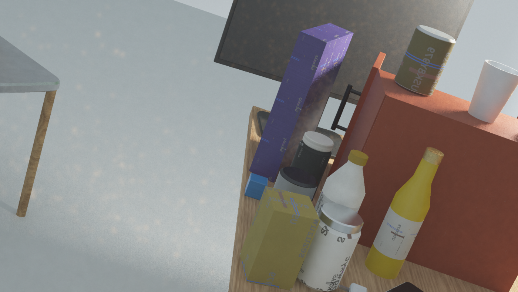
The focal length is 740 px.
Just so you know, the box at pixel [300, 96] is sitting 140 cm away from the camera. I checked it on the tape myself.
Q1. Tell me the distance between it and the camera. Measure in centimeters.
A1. 140

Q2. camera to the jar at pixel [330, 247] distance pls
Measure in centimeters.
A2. 111

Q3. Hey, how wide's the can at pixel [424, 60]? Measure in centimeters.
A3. 7

